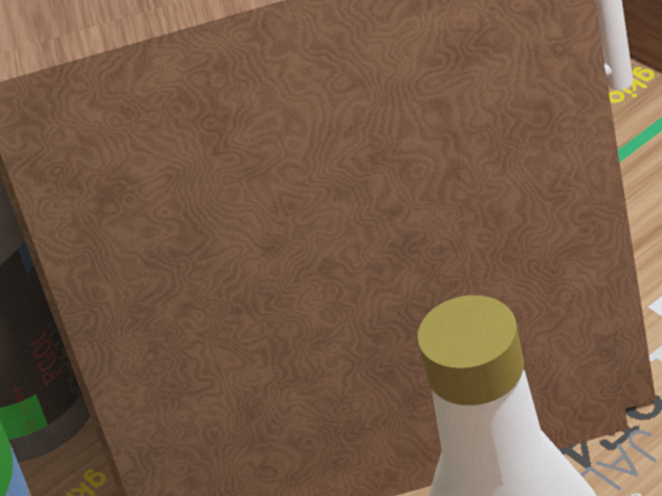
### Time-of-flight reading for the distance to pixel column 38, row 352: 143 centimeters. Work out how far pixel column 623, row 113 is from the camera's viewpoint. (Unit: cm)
about 158.6 centimeters

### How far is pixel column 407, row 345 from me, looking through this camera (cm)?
about 133.2 centimeters

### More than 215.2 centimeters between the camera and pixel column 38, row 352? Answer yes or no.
no

